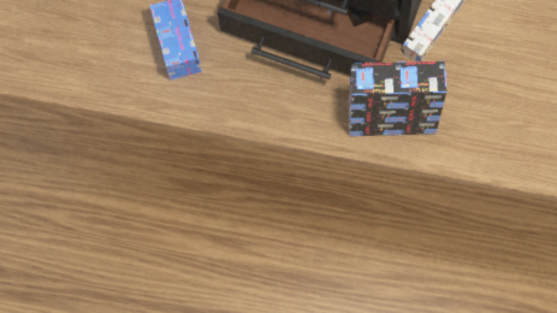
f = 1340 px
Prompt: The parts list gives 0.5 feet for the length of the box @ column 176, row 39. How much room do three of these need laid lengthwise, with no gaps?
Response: 1.5 feet

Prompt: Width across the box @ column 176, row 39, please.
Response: 0.2 feet

